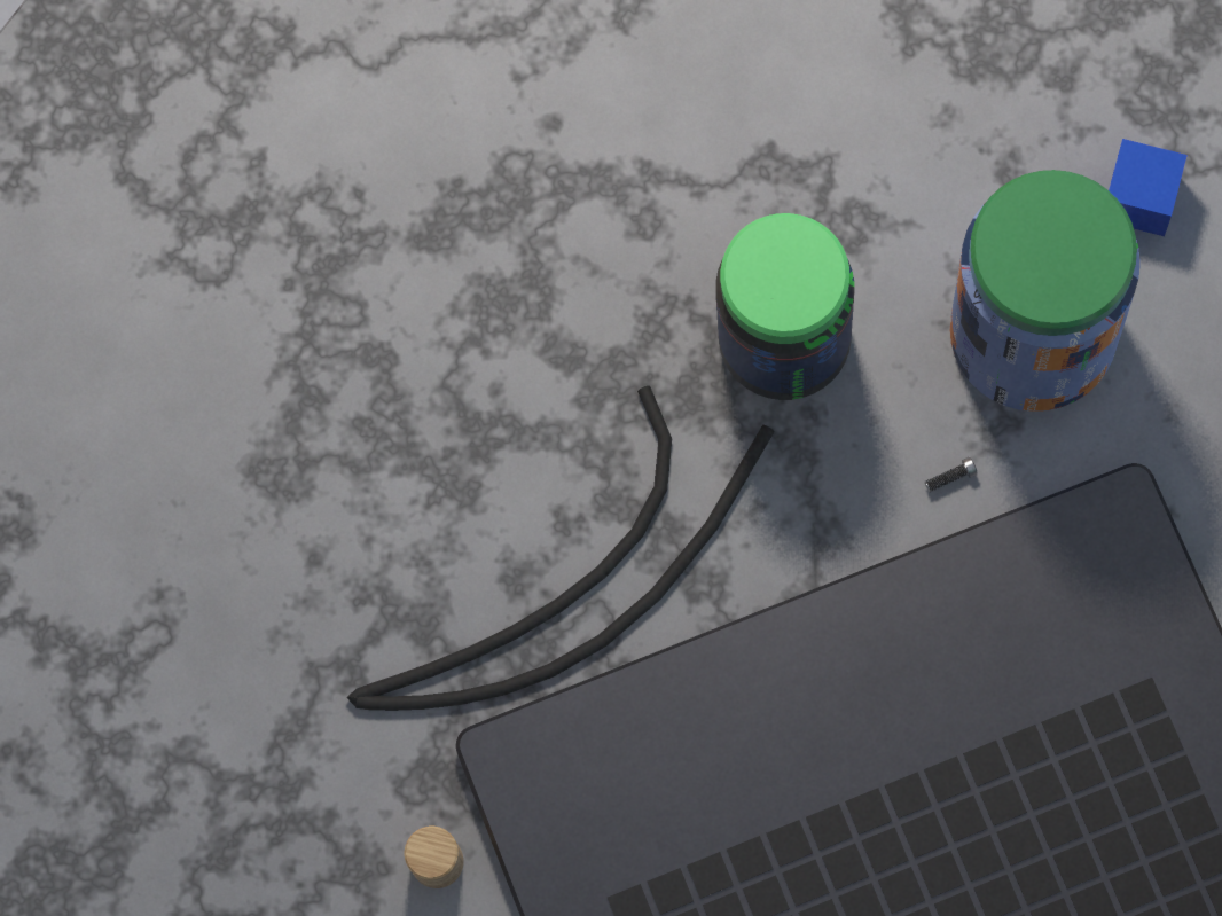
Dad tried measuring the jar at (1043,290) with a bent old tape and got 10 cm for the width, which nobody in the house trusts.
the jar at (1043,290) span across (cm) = 8
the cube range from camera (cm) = 163
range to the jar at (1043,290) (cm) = 151
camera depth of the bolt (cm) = 162
